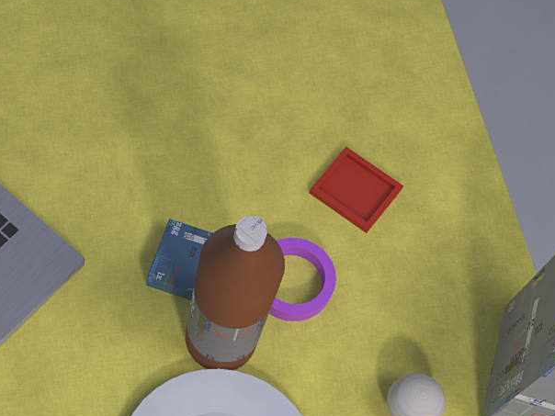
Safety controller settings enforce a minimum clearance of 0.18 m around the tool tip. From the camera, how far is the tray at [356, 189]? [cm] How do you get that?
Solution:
Actual size ~ 9.2 cm
Opposite edges: (327, 169), (385, 210)
Size in the image = sqrt((385 - 327)**2 + (210 - 169)**2) = 71 px
Focal length ~ 1050 px
Distance from the camera = focal length * actual size / size in the image = 1050 * 9.2 / 71 = 136.1 cm
